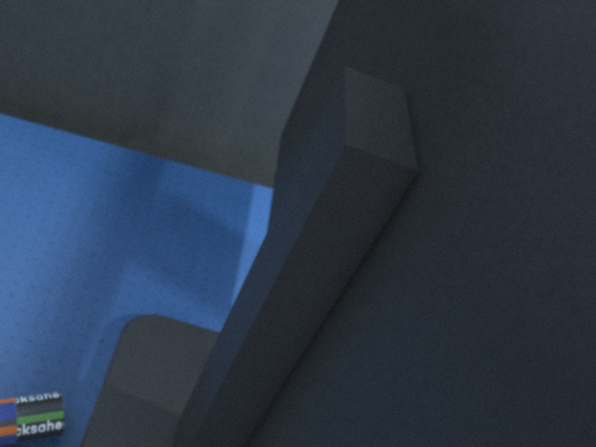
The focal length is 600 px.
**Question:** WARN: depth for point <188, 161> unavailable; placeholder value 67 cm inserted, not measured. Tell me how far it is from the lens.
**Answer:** 67.7 cm

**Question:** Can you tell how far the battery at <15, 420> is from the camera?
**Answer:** 34.2 cm

